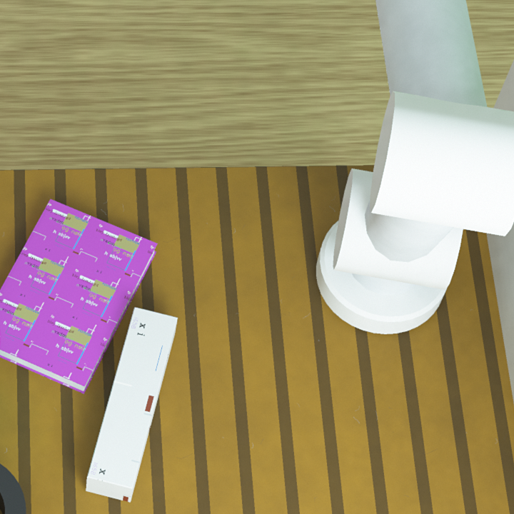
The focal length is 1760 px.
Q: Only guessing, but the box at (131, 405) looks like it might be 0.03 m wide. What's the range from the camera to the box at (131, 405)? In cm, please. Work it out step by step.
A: Real span ≈ 4.4 cm
Edges: (109, 398), (154, 410)
Apparent span = √((154 − 109)² + (410 − 398)²) = 47 px
Distance from the camera = focal length × real span ÷ apparent span = 1760 × 4.4 ÷ 47 = 164.8 cm
